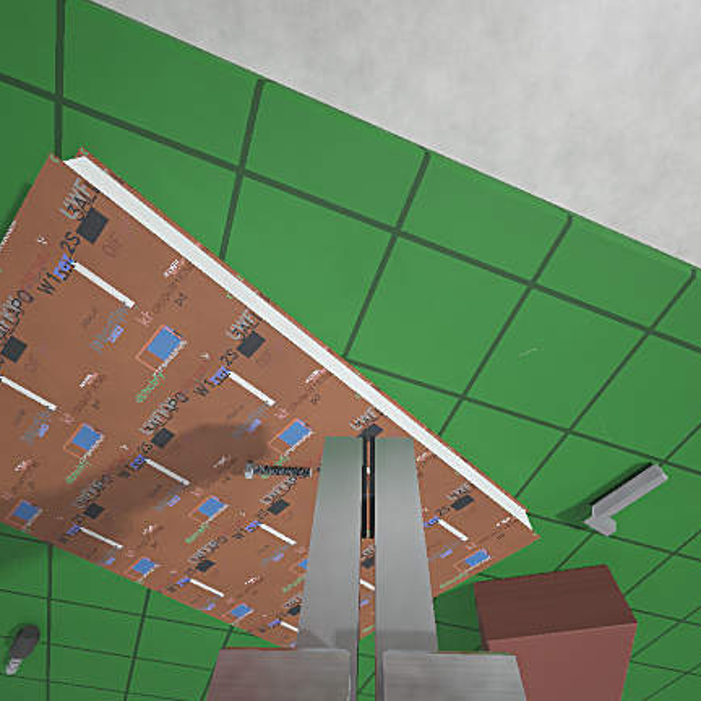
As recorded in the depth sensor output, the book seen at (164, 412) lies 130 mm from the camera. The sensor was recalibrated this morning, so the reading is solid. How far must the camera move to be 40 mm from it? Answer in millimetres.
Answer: 90 mm.
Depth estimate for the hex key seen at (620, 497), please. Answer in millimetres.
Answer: Approx. 156 mm.
